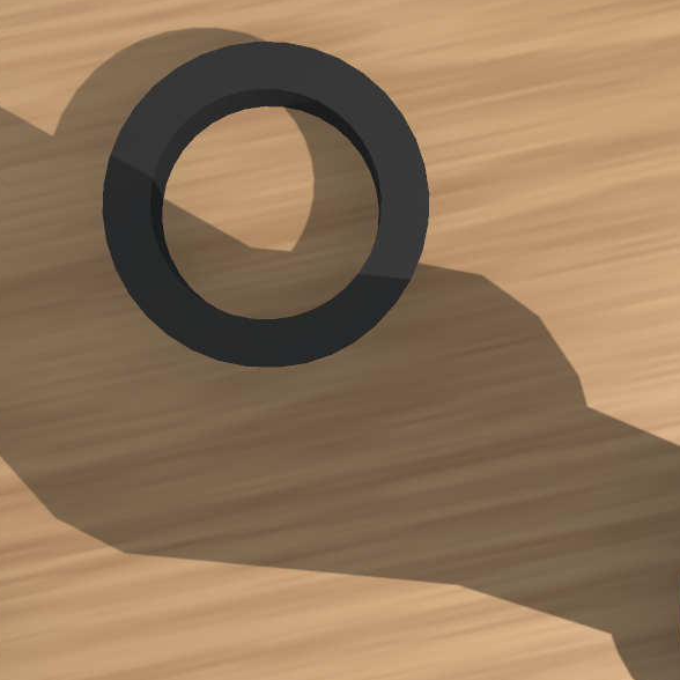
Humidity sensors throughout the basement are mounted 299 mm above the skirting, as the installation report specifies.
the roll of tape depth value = 353 mm
